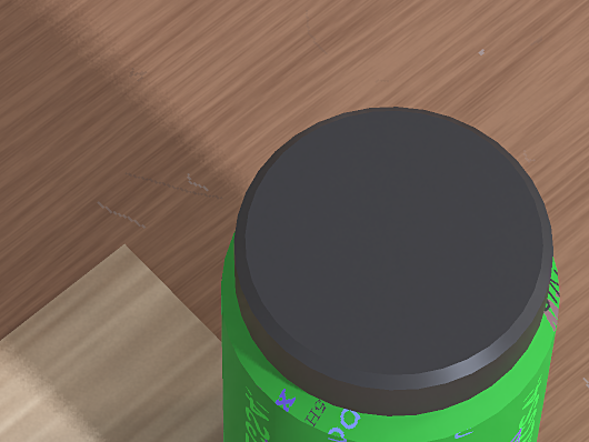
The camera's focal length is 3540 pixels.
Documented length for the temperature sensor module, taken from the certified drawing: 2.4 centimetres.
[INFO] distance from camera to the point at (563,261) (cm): 76.7
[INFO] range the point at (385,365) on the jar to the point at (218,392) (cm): 13.2
